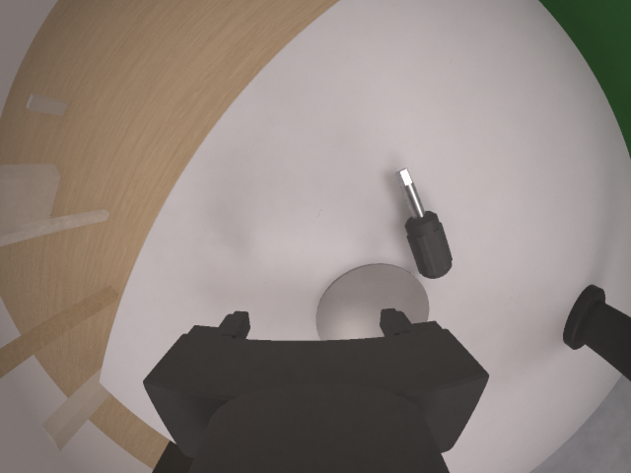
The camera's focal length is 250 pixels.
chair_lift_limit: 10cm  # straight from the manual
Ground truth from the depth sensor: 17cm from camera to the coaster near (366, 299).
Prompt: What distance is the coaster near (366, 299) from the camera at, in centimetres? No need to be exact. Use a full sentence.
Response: Relative to the camera, the coaster near (366, 299) sits at a depth of 17cm.

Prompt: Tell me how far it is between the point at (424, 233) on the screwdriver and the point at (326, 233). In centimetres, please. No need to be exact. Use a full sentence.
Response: Going straight from the point at (424, 233) on the screwdriver to the point at (326, 233) covers 6cm.

